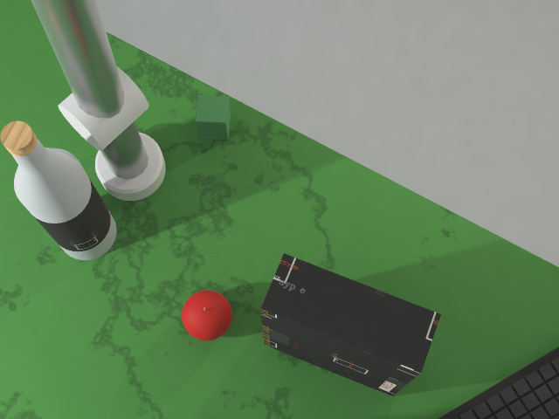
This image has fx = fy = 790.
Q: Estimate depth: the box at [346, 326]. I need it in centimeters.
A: 78.7
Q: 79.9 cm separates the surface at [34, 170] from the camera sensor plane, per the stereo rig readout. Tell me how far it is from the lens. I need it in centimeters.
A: 79.9
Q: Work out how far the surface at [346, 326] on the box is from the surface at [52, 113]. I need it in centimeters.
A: 54.8
